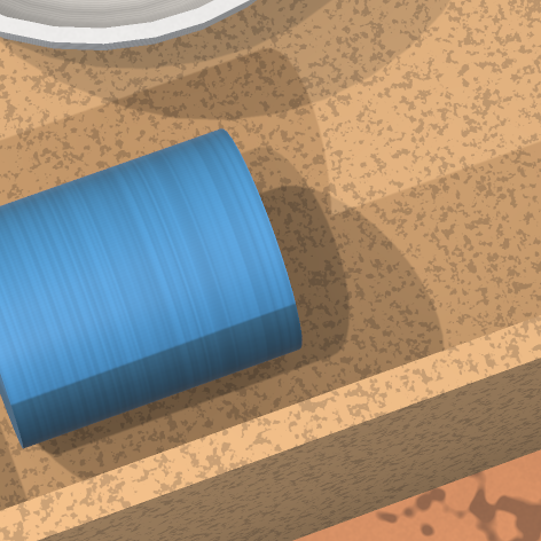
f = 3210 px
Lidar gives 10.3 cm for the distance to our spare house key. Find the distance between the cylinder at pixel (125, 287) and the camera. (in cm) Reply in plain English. Close to 54.9 cm.
